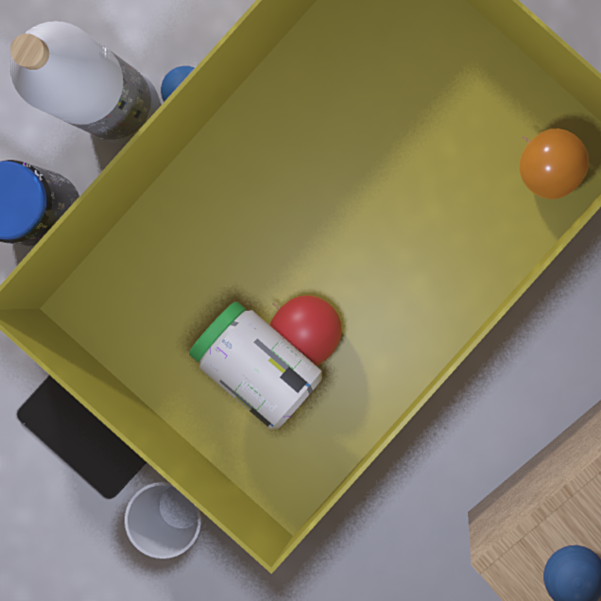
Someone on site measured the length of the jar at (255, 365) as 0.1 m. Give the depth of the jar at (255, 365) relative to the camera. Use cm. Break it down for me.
Actual size = 10.0 cm (as stated)
Edge pixels: (210, 325), (300, 404)
Size in the image = sqrt((300 - 210)**2 + (404 - 325)**2) = 120 px
Focal length ~ 1220 px
Distance from the camera = focal length * actual size / size in the image = 1220 * 10.0 / 120 = 101.7 cm
